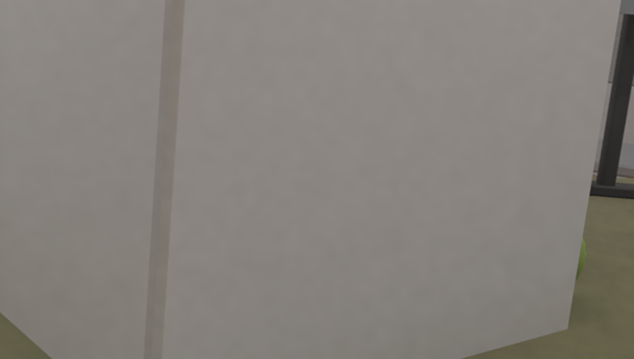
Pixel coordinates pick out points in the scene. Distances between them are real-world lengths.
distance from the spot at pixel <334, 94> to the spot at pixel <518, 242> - 166 millimeters
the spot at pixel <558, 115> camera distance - 488 millimeters
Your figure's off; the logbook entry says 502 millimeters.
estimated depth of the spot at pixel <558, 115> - 502 millimeters
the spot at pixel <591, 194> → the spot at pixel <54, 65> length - 707 millimeters
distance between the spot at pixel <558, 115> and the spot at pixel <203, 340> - 245 millimeters
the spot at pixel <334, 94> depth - 393 millimeters
